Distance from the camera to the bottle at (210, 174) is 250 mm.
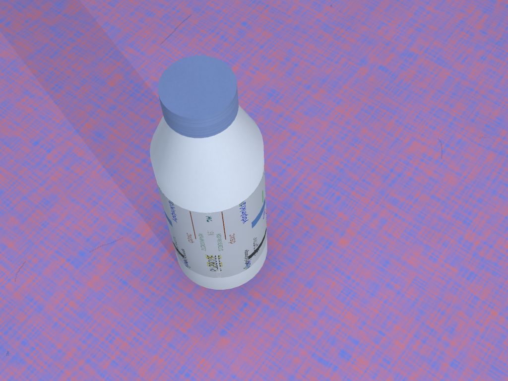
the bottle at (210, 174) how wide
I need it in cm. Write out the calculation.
Depth = 25.0 cm, as given
Opposite edges: (155, 175), (264, 169)
Size in the image = √((264 − 155)² + (175 − 169)²) = 109 px
Focal length ≈ 780 px
Actual size = depth × size in the image ÷ focal length = 25.0 × 109 ÷ 780 = 3.5 cm
